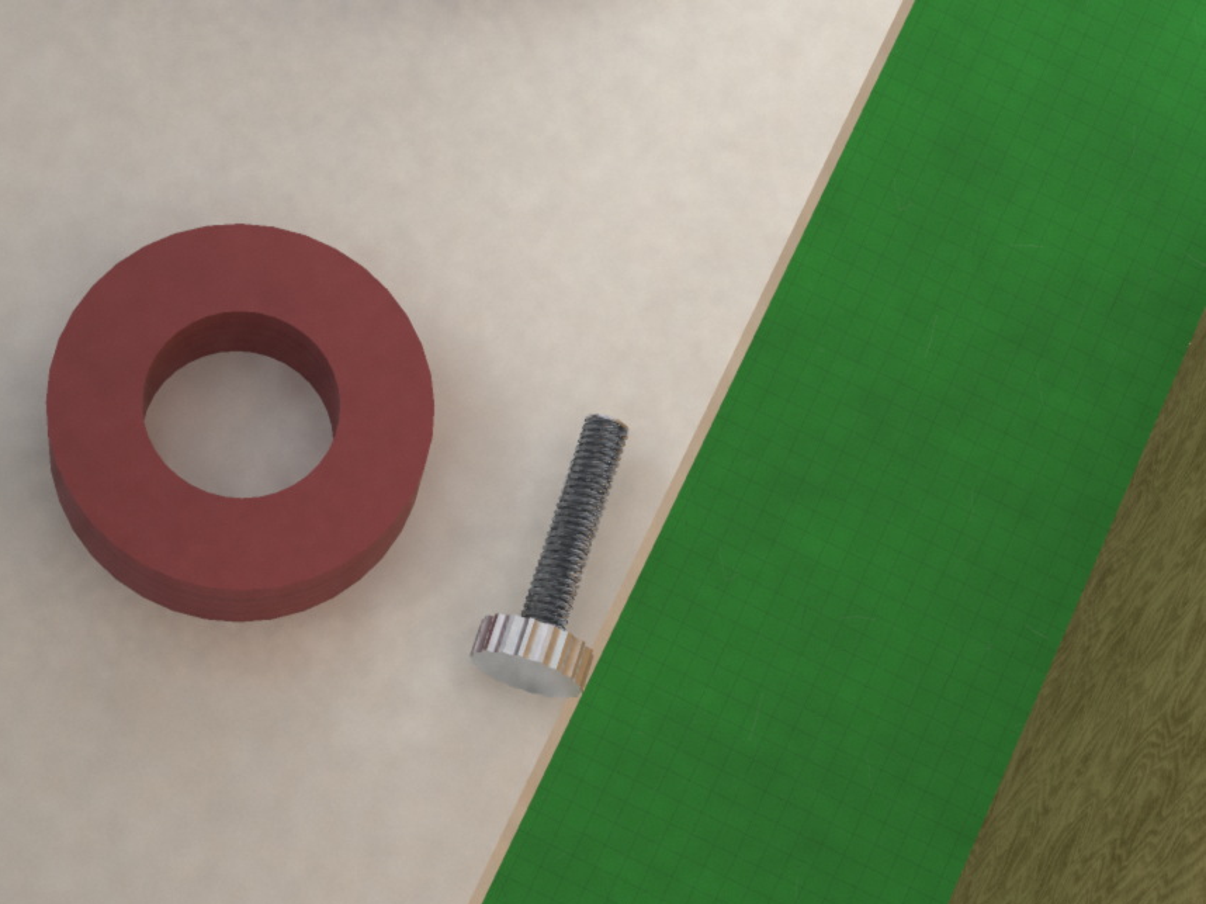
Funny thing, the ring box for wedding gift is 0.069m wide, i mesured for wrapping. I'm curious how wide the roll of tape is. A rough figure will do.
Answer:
approx. 0.06m
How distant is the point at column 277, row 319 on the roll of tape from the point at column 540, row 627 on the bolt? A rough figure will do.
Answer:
approx. 0.07m
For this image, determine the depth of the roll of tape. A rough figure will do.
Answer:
approx. 0.55m
